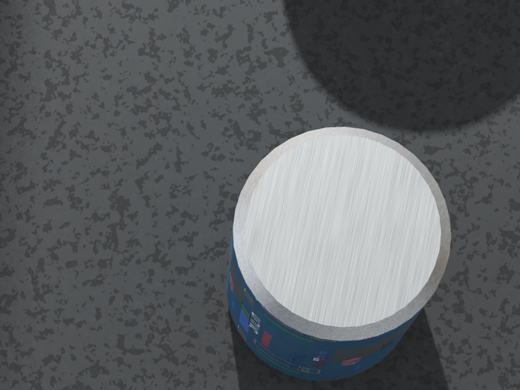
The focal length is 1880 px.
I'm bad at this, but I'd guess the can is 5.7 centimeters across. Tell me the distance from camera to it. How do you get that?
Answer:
True size ≈ 7.3 cm
Edge pixels: (231, 241), (445, 268)
Size in pixels = √((445 − 231)² + (268 − 241)²) = 216 px
Distance = focal length × true size ÷ size in pixels = 1880 × 7.3 ÷ 216 = 63.5 cm
